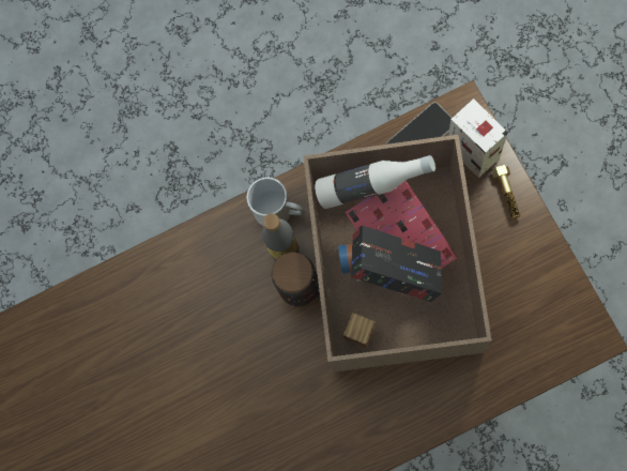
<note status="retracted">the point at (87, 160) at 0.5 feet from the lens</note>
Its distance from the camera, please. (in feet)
About 9.3 feet.
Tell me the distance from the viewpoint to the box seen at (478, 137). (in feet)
About 6.2 feet.
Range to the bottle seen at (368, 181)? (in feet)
About 6.1 feet.
